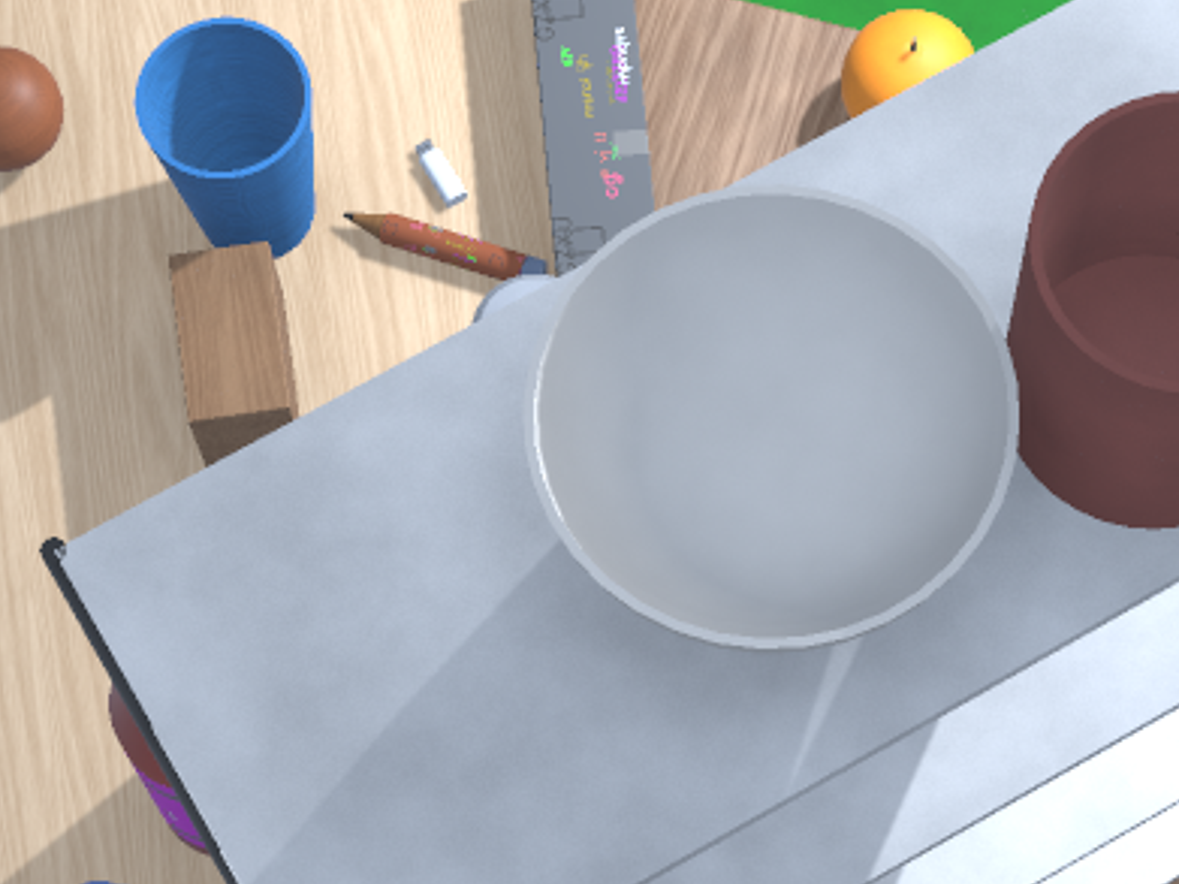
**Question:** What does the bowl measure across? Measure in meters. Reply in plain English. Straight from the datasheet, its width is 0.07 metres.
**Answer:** 0.07 metres, as you mentioned.

